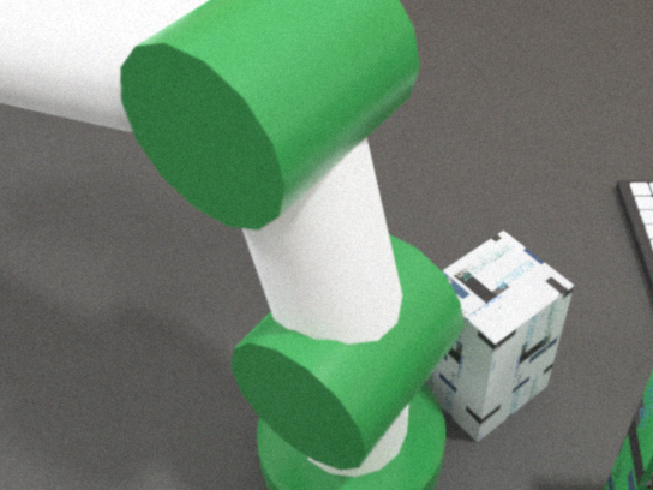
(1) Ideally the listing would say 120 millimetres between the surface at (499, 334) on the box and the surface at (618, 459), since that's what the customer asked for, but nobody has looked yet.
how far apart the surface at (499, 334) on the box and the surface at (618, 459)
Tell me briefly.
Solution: From the surface at (499, 334) on the box to the surface at (618, 459) it is 125 millimetres.
